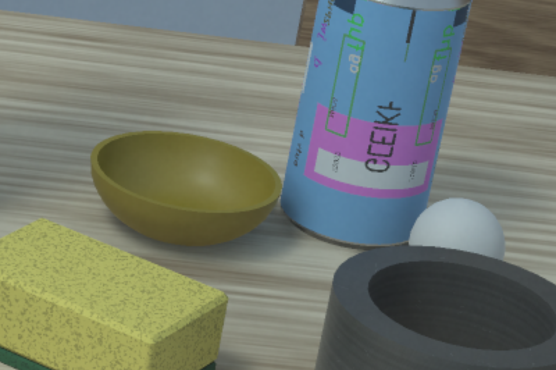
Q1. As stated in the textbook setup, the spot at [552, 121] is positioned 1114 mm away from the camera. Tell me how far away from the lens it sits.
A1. 1114 mm

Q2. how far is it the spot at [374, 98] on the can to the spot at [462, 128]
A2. 157 mm

